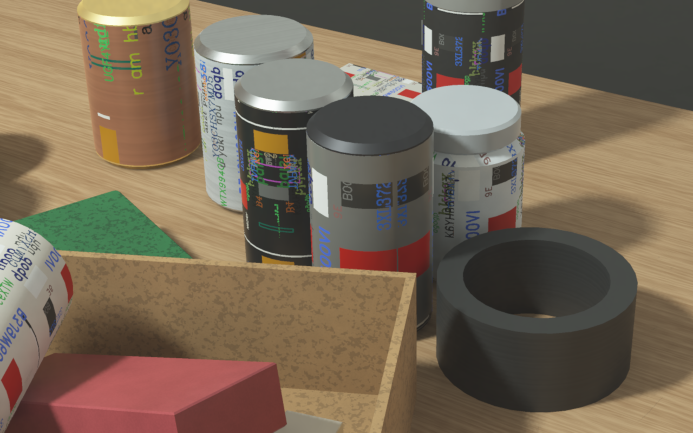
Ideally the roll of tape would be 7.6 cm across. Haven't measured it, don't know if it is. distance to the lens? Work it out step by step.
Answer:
True size ≈ 10.0 cm
Edges: (436, 317), (633, 321)
Size in pixels = √((633 - 436)² + (321 - 317)²) = 197 px
Focal length ≈ 1360 px
Depth = focal length × true size / size in pixels = 1360 × 10.0 / 197 = 69.0 cm
